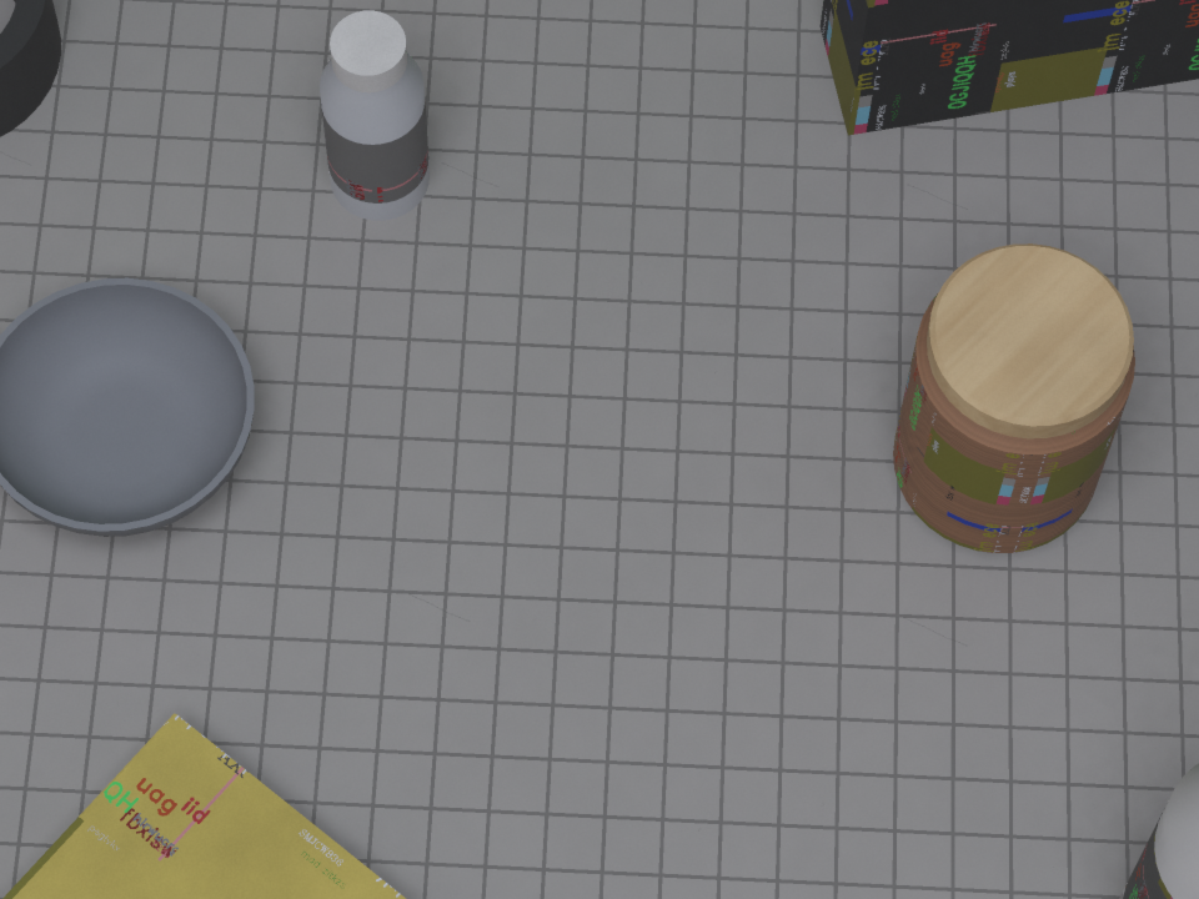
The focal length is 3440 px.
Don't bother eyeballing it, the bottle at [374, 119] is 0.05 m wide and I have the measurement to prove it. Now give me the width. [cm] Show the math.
Physical size = 5.0 cm, as given
There's nothing to calculate: the width is 5.0 cm.
